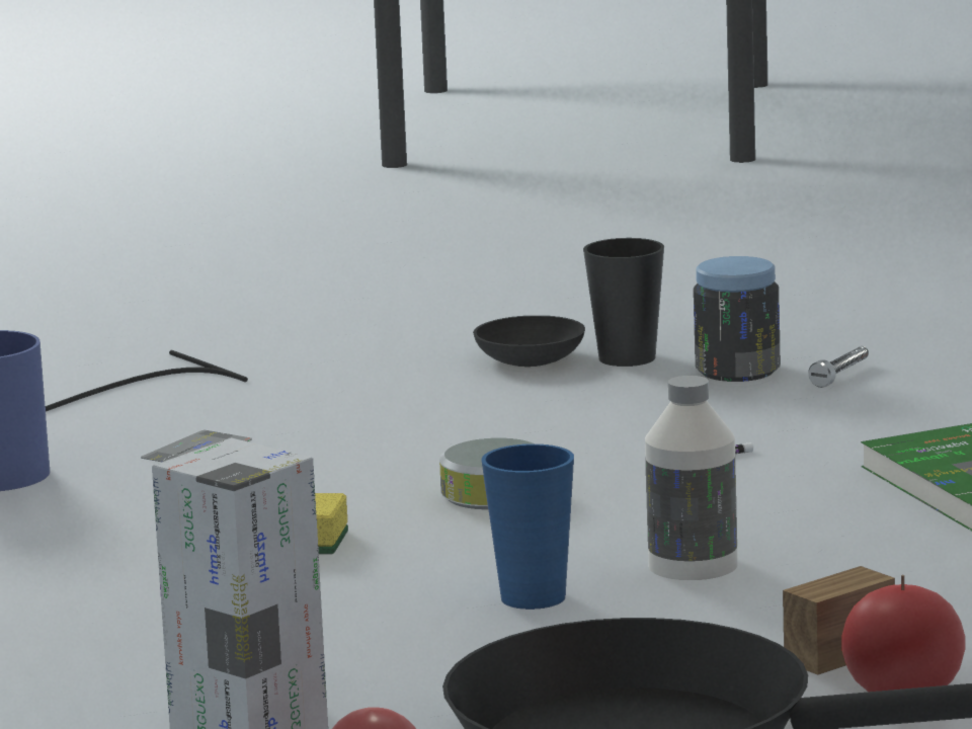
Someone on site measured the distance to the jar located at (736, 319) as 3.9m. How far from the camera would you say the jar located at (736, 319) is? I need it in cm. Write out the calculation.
Distance from the camera = 390.0 cm (your figure)
So the depth is 390.0 cm.
